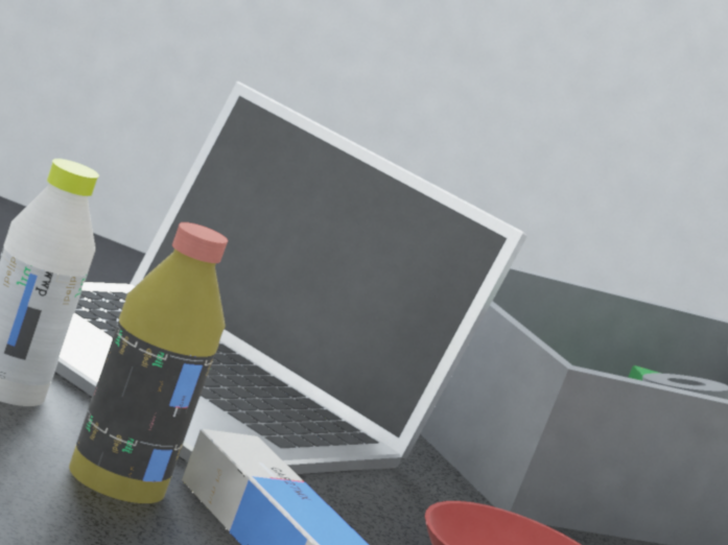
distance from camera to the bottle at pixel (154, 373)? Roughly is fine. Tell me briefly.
118 cm from the camera.
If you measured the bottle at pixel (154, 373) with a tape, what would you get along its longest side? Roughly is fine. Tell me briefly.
Somewhere around 17 cm.
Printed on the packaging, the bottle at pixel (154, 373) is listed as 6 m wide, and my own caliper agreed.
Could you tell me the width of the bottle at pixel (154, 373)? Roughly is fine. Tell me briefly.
Roughly 6 cm. The 6 m figure must have the wrong number or unit.
